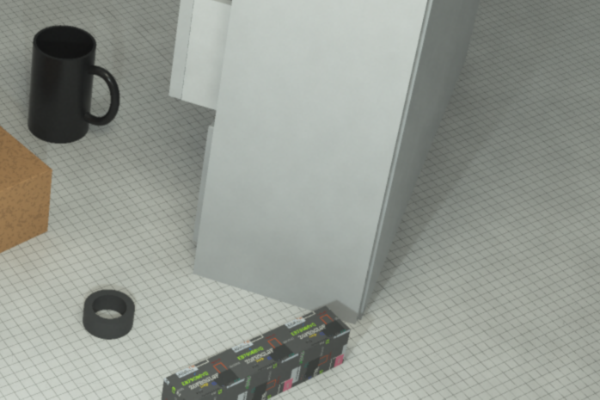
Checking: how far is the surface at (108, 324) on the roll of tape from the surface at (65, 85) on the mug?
~1 foot

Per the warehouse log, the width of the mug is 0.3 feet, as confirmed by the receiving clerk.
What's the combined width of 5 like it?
It works out to 1.5 feet.

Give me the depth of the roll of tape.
The camera is 4.9 feet from the roll of tape.

